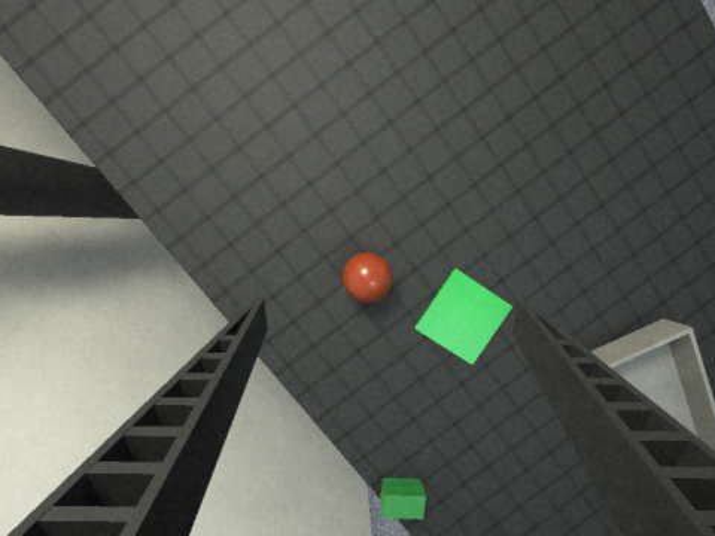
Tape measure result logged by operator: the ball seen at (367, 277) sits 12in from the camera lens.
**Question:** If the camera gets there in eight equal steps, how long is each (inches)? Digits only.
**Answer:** 1.5

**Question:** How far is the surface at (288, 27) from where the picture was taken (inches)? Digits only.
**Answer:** 12.6

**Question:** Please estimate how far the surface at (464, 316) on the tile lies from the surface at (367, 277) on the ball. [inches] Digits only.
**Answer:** 4.7

